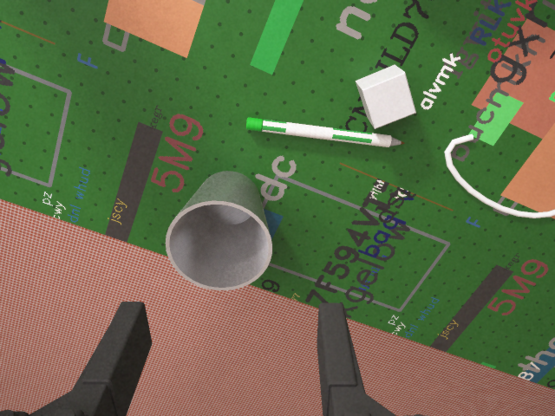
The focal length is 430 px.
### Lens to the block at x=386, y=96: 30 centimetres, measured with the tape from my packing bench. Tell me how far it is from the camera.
30 centimetres.

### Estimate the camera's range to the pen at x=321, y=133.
Approx. 33.4 centimetres.

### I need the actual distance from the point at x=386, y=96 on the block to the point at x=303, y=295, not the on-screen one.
Approx. 20.6 centimetres.

